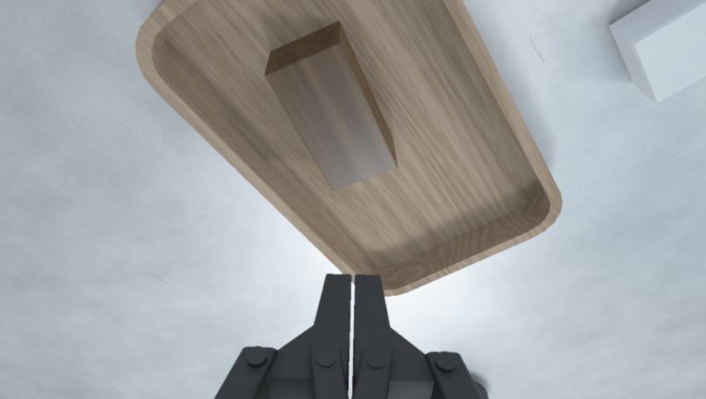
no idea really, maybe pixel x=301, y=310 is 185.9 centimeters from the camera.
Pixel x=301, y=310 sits 33.8 centimeters from the camera.
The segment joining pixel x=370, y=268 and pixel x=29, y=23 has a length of 21 centimeters.
